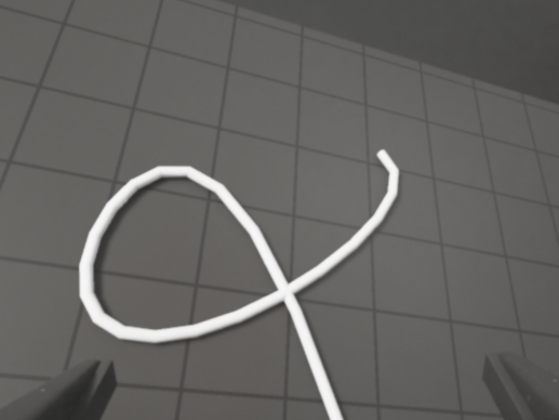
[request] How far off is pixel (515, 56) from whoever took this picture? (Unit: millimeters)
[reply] Approx. 1600 millimetres
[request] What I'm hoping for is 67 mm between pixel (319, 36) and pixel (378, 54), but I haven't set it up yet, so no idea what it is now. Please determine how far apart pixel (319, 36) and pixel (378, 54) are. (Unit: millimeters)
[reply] Approx. 36 millimetres
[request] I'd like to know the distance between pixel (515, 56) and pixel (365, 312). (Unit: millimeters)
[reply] Approx. 1691 millimetres
